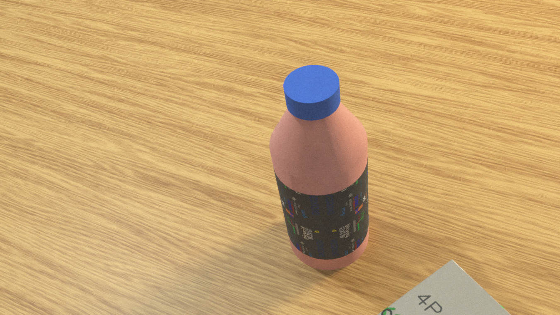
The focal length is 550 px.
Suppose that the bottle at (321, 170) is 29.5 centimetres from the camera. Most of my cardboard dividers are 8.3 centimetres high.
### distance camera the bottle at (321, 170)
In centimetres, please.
29.5 centimetres from the camera.

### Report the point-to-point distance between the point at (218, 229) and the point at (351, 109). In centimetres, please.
It comes to 15.6 centimetres.

